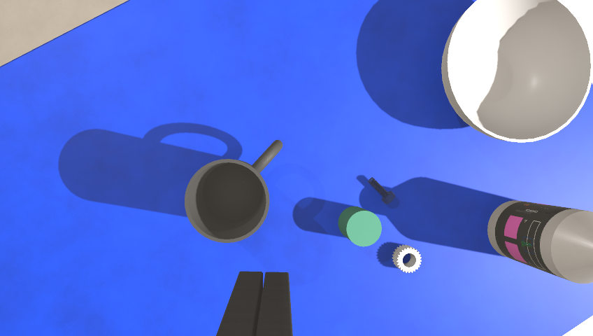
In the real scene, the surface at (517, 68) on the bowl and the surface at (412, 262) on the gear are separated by 0.26 metres, point to point.
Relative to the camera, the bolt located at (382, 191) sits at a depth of 0.45 metres.
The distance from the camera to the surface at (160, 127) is 0.44 metres.
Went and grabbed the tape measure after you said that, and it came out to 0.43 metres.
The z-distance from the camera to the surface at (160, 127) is 0.43 metres.
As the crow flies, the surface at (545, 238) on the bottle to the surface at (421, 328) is 0.17 metres.
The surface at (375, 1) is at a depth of 0.45 metres.
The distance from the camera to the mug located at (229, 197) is 0.43 metres.
